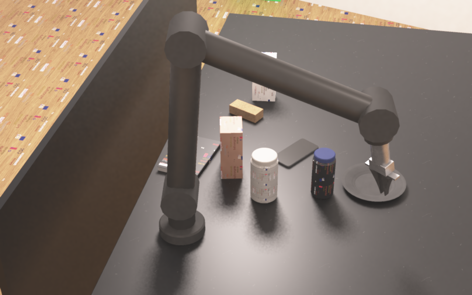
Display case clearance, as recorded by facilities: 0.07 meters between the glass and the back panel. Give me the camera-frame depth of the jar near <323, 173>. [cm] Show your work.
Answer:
Real size ≈ 15.4 cm
Opposite edges: (321, 199), (325, 147)
Apparent size = √((325 - 321)² + (199 - 147)²) = 52 px
Focal length ≈ 780 px
Distance from the camera = focal length × real size / apparent size = 780 × 15.4 / 52 = 231.0 cm
